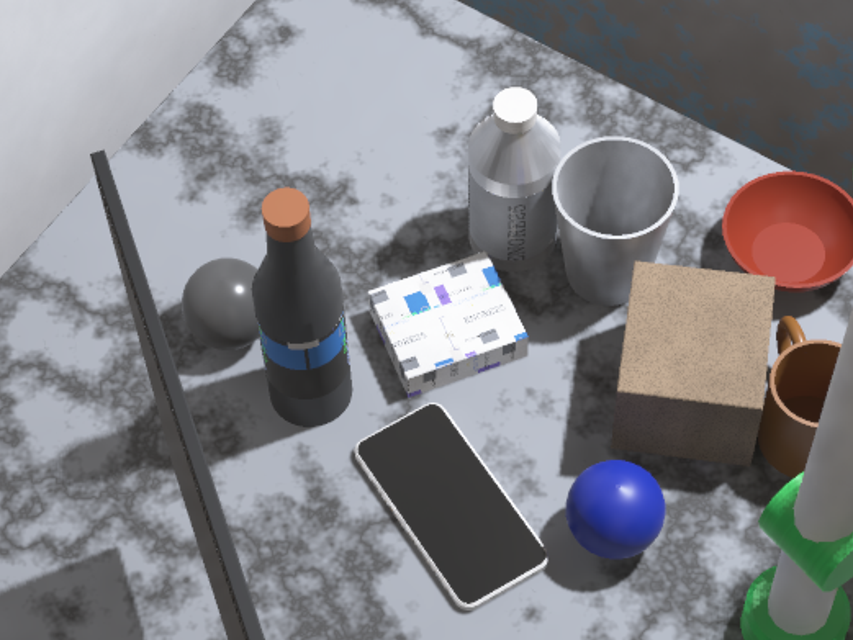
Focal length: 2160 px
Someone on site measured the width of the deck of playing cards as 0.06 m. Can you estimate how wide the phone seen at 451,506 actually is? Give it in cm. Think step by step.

Distance from the camera ≈ 148.9 cm
Endpoints: (408, 535), (493, 476)
Apparent span = √((493 - 408)² + (535 - 476)²) = 103 px
True span = distance from the camera · apparent span / focal length = 148.9 · 103 / 2160 = 7.1 cm
